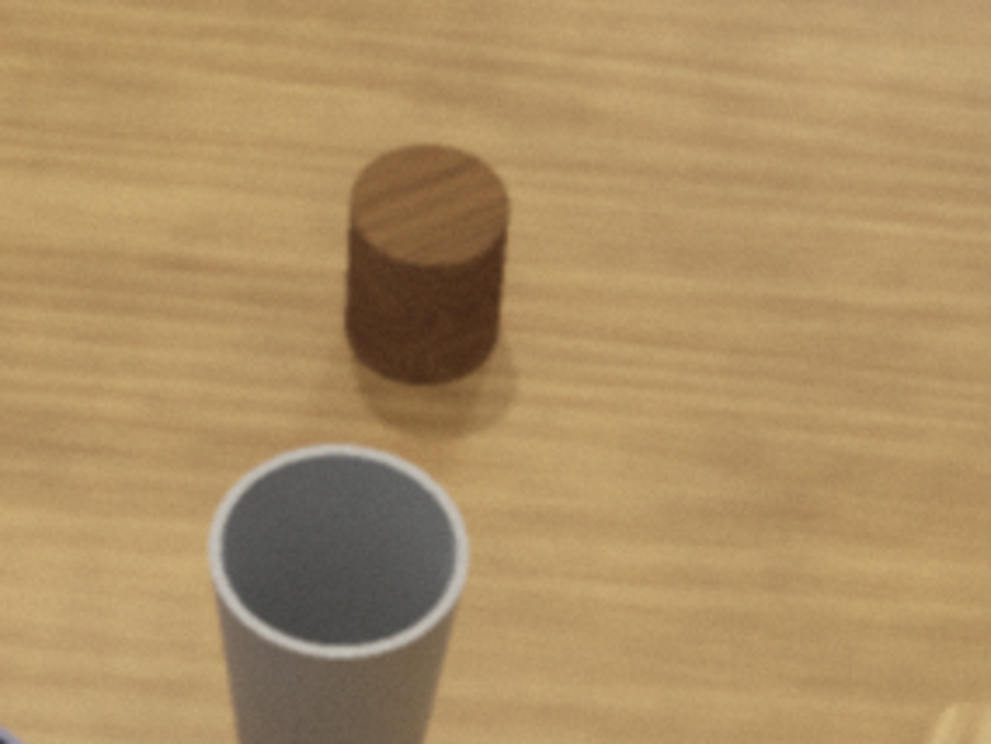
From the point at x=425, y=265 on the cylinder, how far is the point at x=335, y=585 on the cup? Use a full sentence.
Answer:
Going straight from the point at x=425, y=265 on the cylinder to the point at x=335, y=585 on the cup covers 0.12 meters.
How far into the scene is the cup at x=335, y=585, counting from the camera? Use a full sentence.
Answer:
The camera sees the cup at x=335, y=585 at a depth of 1.24 meters.
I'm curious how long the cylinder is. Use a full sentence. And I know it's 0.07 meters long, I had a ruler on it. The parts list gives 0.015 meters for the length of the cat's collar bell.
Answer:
The true length of the cylinder, not its pixel size, is 0.07 meters.
